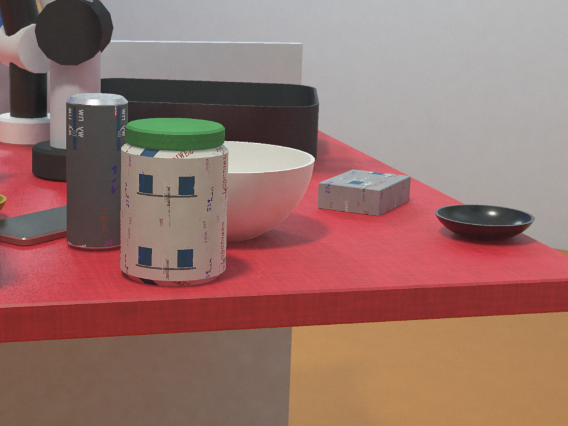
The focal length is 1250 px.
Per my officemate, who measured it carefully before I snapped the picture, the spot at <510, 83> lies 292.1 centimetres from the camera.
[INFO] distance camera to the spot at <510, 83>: 292.1 centimetres
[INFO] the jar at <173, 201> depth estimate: 73.4 centimetres
